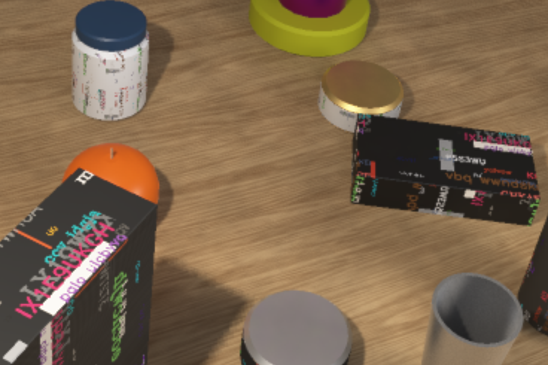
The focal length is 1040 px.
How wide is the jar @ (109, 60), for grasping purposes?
68 mm
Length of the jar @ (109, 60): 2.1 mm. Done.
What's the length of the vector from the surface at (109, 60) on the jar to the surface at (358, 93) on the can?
248 mm
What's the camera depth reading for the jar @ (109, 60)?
956 mm
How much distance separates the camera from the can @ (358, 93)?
1046 mm
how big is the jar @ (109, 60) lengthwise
That 2.1 mm doesn't fit this picture. I'd estimate 114 mm.
